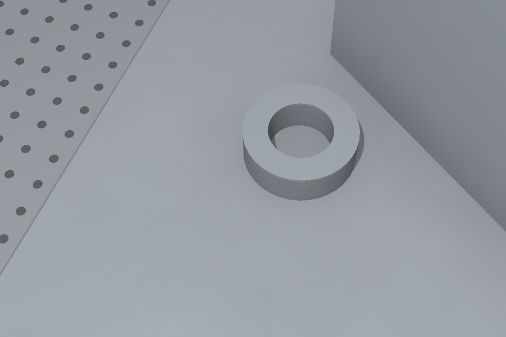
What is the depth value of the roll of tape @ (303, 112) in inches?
16 inches

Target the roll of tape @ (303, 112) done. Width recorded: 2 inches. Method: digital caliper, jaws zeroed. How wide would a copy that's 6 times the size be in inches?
12 inches

